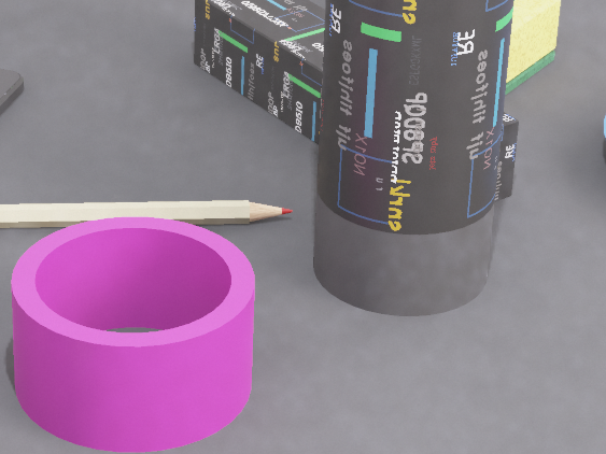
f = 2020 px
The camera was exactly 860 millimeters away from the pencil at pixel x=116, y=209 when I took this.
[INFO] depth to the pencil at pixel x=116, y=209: 860 millimeters.
